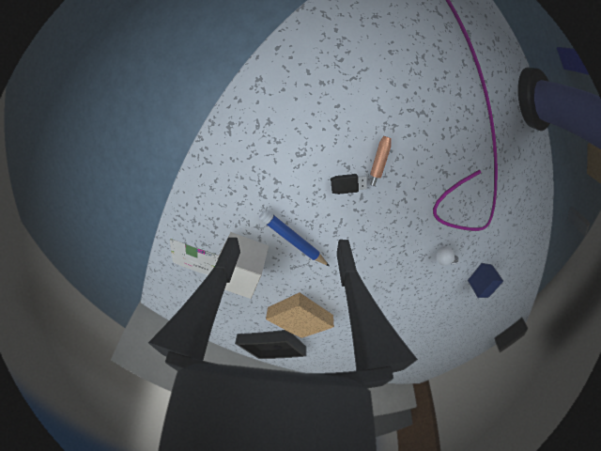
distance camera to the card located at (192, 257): 273mm.
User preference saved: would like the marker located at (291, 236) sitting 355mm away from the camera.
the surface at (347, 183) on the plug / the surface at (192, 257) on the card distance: 240mm.
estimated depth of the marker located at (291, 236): 227mm.
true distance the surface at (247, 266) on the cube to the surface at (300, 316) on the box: 143mm.
